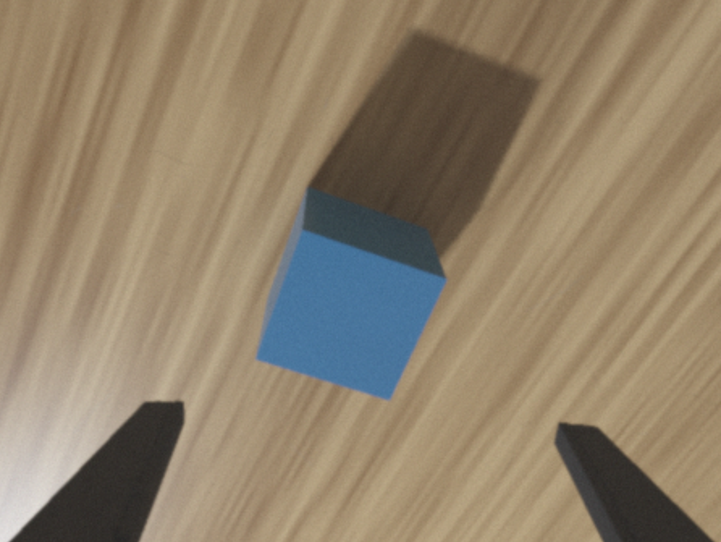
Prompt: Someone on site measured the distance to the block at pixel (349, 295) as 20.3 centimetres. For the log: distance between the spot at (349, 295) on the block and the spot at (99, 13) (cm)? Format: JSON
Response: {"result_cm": 11.8}

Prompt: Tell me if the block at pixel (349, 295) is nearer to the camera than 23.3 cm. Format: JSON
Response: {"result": true}

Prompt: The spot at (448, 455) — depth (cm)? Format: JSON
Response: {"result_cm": 28.4}

